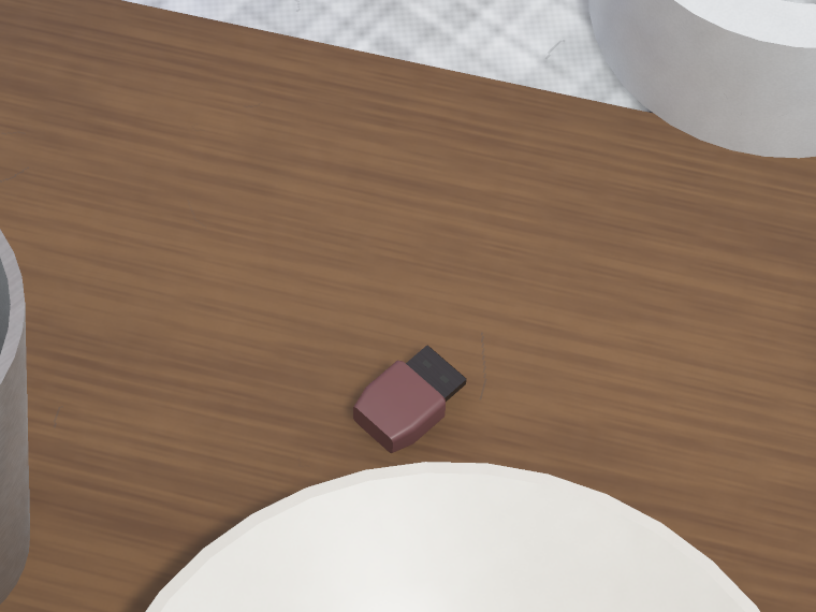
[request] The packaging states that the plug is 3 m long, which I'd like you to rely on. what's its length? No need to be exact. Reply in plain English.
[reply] I think there's been a mix-up: it looks like 3 centimeters, not 3 m.
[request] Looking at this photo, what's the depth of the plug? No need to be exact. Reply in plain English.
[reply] That's 57 centimeters.
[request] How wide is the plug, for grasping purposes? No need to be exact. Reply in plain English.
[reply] That'd be about 2 centimeters.
